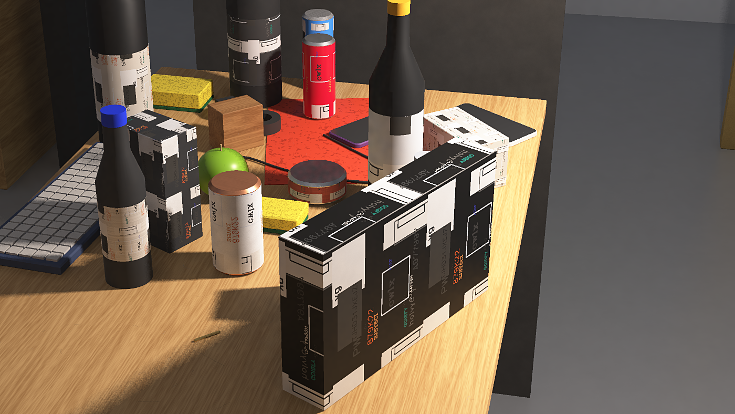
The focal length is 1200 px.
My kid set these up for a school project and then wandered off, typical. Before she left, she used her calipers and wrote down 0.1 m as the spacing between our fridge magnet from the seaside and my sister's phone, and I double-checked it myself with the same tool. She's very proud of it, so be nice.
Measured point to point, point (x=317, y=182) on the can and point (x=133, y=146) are 0.3 m apart.
